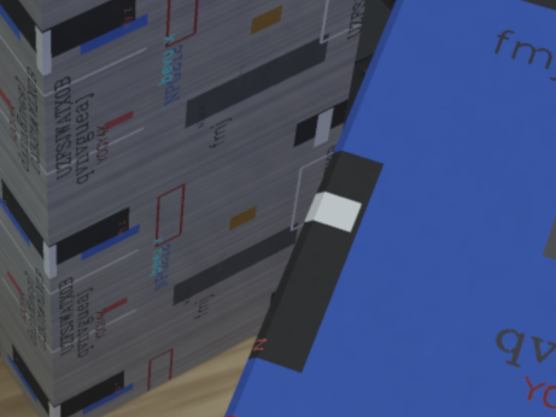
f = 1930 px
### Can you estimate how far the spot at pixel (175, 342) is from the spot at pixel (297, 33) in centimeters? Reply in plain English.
Measured point to point, the spot at pixel (297, 33) and the spot at pixel (175, 342) are 9.1 centimeters apart.

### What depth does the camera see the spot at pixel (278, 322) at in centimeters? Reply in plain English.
The range from the camera to the spot at pixel (278, 322) is 17 centimeters.

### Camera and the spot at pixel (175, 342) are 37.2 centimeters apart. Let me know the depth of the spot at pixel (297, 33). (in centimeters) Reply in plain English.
The depth of the spot at pixel (297, 33) is 31.2 centimeters.

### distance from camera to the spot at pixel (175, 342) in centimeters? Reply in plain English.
The distance between the lens and the spot at pixel (175, 342) is 37.2 centimeters.

